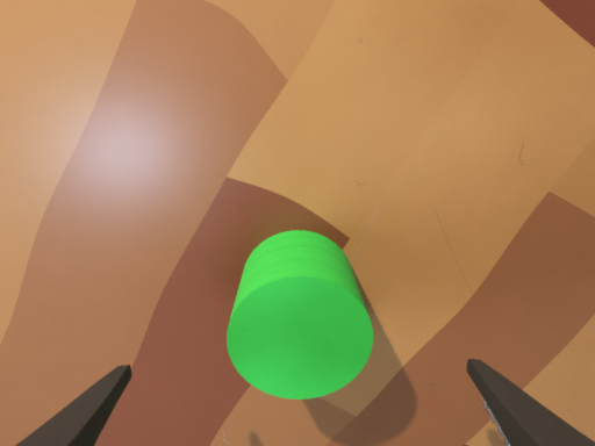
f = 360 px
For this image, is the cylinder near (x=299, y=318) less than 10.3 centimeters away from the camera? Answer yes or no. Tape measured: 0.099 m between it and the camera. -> yes
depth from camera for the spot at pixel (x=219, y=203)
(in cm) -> about 12.5 centimeters
